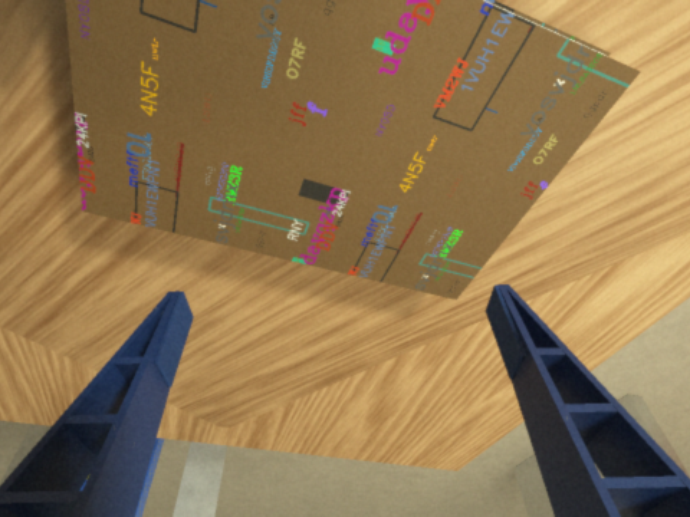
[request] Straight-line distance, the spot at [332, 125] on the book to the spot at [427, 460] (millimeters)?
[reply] approx 492 mm
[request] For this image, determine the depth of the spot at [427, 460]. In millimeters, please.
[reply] It's about 543 mm away.
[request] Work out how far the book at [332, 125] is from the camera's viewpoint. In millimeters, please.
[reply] The camera is 196 mm from the book at [332, 125].
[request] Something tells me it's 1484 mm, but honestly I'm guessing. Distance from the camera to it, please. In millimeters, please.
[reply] Roughly 196 mm.
